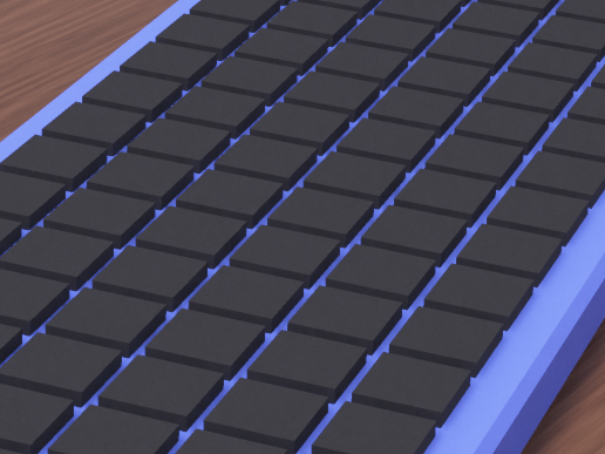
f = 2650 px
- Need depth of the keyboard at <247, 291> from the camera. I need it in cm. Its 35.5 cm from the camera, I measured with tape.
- 35.5 cm
